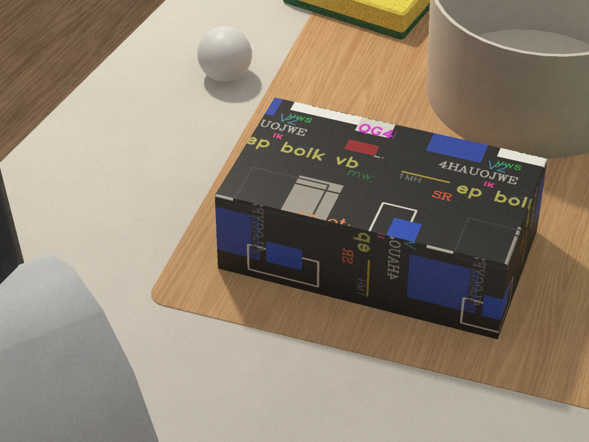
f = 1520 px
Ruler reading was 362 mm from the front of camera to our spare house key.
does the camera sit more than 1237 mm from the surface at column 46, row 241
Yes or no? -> no
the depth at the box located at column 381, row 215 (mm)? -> 982
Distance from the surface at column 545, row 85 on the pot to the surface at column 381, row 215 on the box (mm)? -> 185
